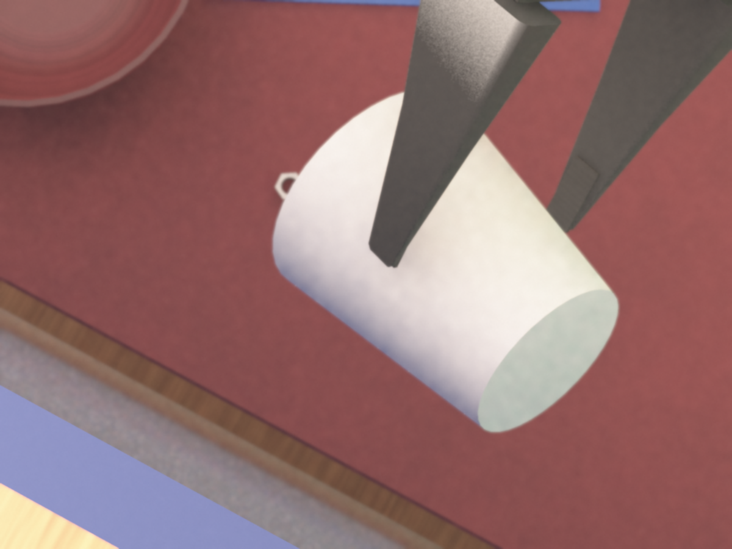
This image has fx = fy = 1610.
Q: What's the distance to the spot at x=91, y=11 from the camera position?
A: 82.8 centimetres
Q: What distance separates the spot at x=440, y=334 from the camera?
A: 53.1 centimetres
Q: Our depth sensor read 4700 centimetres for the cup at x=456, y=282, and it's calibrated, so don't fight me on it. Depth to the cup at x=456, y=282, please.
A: I think there's been a mix-up: it looks like 52.8 centimetres, not 4700 centimetres.
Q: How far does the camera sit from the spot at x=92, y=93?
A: 76.9 centimetres
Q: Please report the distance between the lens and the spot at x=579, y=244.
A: 81.7 centimetres
